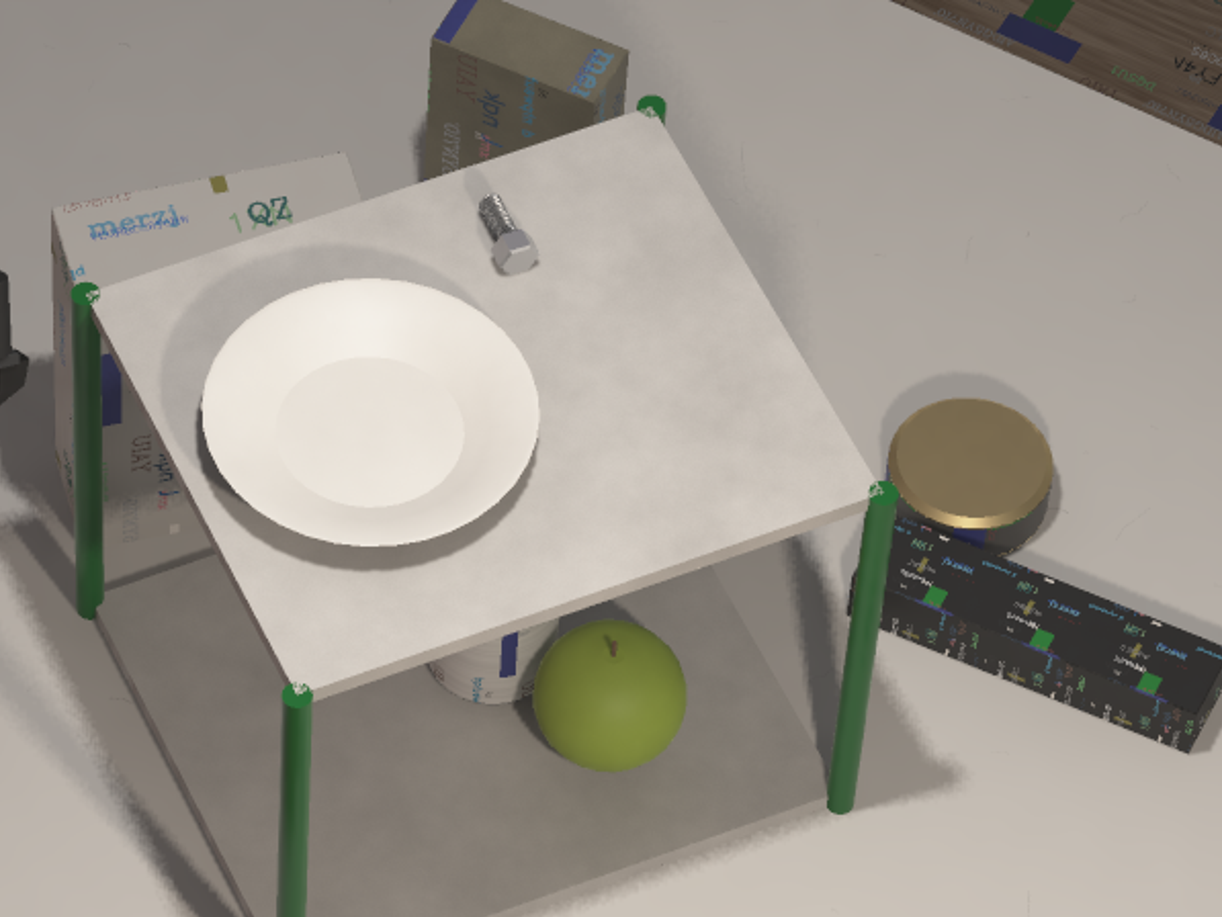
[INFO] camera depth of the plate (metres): 3.36
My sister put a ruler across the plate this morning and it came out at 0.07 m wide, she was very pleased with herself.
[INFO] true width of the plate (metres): 0.07
